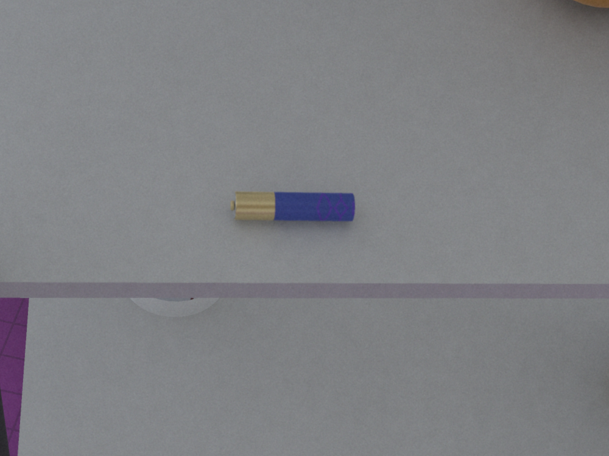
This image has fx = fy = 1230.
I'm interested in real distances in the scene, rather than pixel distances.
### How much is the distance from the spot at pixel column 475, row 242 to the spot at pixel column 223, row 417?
Roughly 234mm

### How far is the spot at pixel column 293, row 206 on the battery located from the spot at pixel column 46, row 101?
Roughly 110mm

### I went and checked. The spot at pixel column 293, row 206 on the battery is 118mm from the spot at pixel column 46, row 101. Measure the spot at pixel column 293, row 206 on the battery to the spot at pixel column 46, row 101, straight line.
118mm

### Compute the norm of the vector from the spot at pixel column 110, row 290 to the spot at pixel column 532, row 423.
Roughly 336mm

